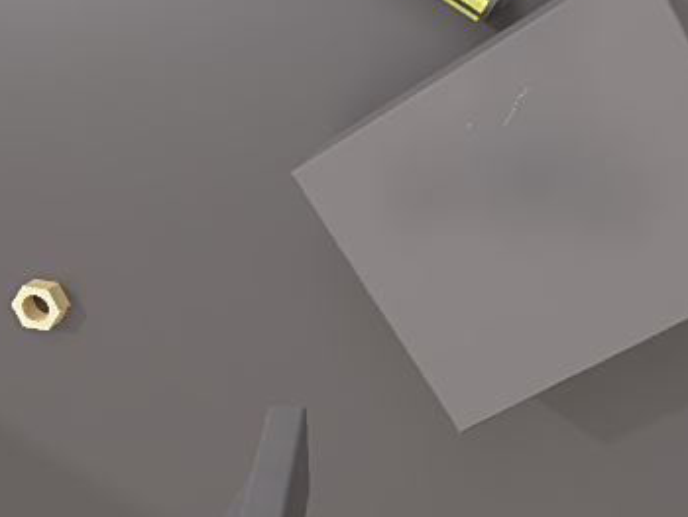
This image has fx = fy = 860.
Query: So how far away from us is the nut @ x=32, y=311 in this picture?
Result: ~331 mm
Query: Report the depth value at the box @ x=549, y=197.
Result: ~227 mm
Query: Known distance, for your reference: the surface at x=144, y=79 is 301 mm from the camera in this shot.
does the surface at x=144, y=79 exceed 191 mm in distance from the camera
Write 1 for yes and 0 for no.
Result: 1
